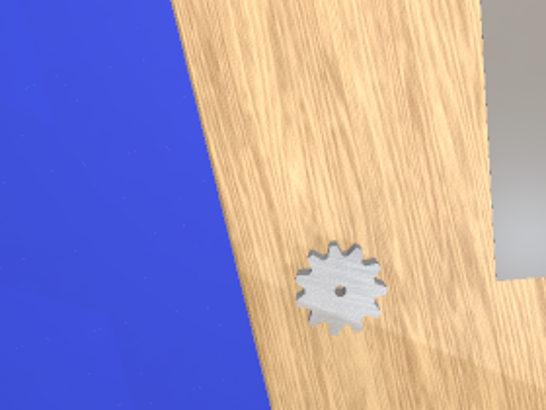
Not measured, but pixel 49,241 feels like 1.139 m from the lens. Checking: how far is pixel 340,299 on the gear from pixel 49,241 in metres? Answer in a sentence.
A string stretched from pixel 340,299 on the gear to pixel 49,241 would measure 1.057 m.
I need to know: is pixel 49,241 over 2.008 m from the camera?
No.
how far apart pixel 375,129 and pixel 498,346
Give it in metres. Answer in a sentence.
The vector from pixel 375,129 to pixel 498,346 has a length of 0.143 m.
